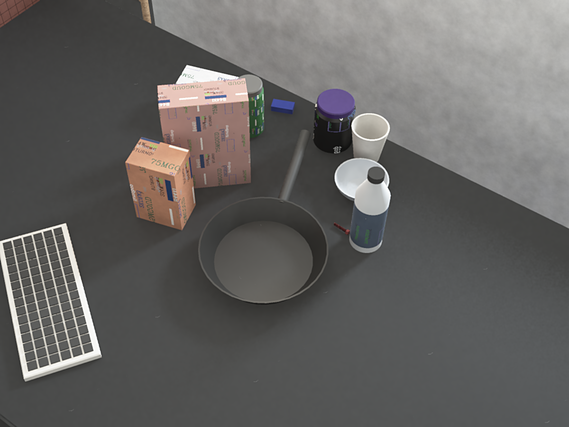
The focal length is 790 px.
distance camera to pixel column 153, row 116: 1.71 m.
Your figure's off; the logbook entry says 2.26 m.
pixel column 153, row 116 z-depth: 2.26 m.
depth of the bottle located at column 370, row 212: 1.85 m.
